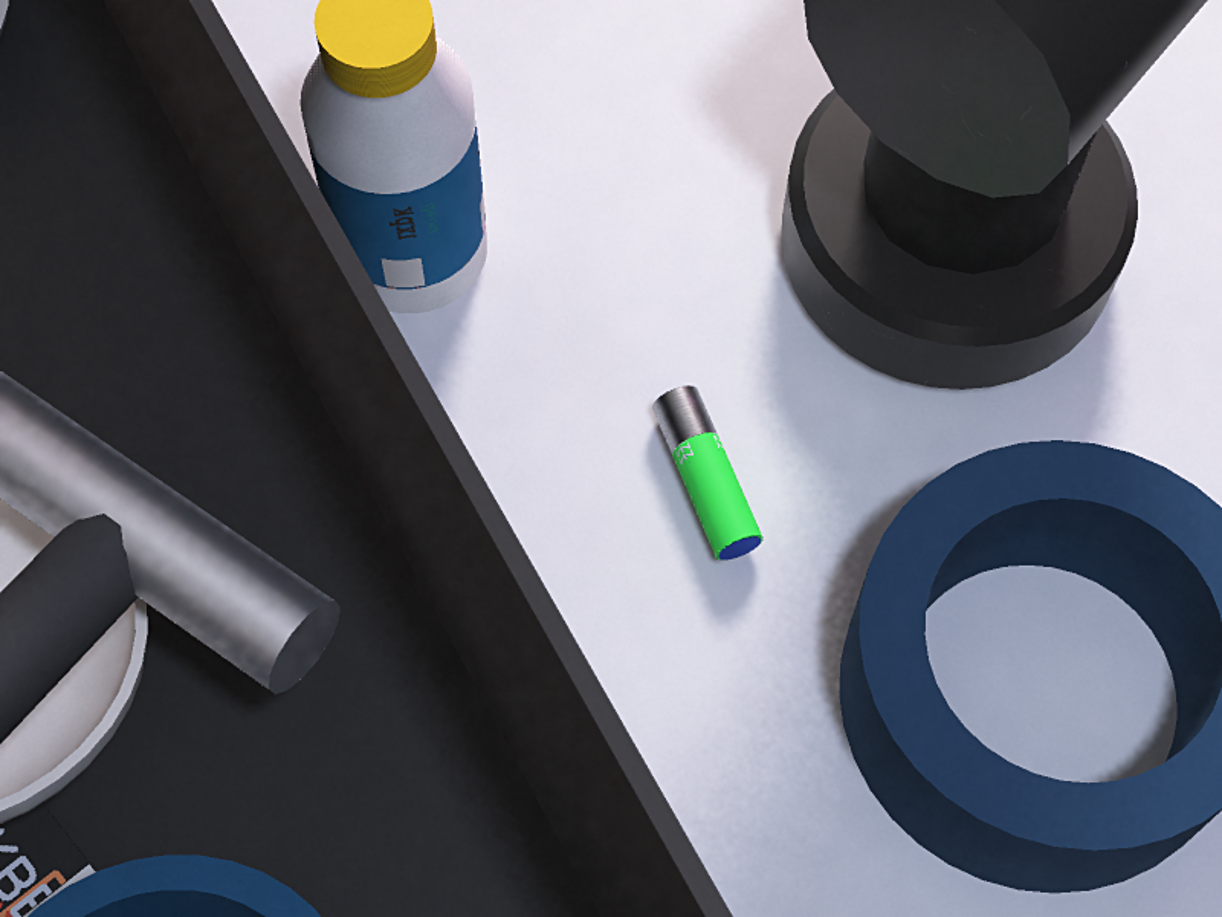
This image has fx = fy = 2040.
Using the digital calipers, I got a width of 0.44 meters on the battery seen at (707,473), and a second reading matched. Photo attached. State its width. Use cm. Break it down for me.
0.44 meters can't be right, so I'll go by the picture.
Distance from the camera ~ 57.5 cm
Edge pixels: (684, 482), (729, 462)
Apparent size = sqrt((729 - 684)**2 + (482 - 462)**2) = 49 px
Real size = distance from the camera * apparent size / focal length = 57.5 * 49 / 2040 = 1.4 cm
